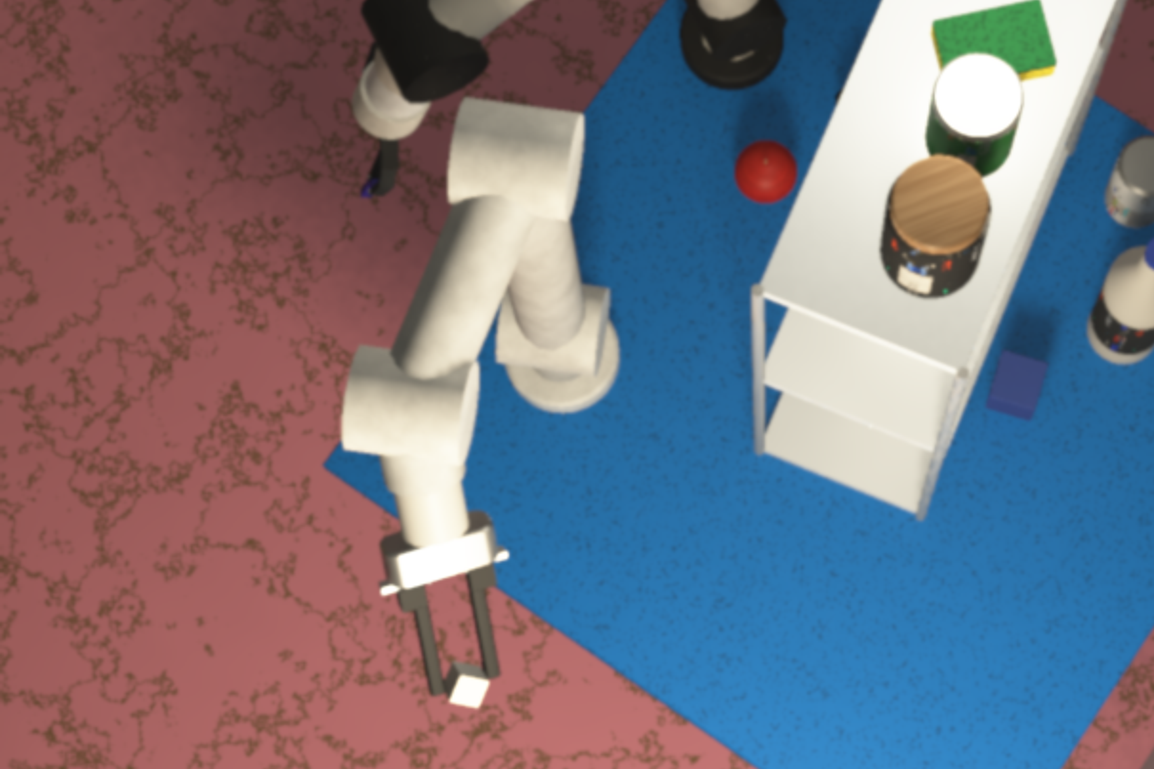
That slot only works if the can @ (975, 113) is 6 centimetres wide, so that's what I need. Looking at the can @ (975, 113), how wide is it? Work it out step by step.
Depth ≈ 221.4 cm
Endpoints: (931, 100), (1017, 125)
Size in the image = √((1017 − 931)² + (125 − 100)²) = 90 px
Focal length ≈ 2800 px
Physical size = depth × size in the image / focal length = 221.4 × 90 / 2800 = 7.1 cm
